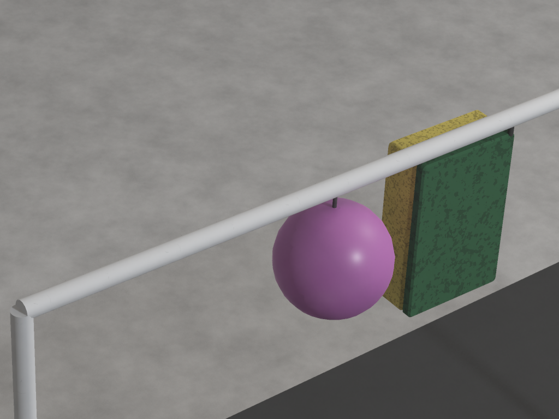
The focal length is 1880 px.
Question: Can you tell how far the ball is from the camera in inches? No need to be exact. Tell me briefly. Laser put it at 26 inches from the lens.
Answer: Measured from the camera, the ball is 26 inches away.

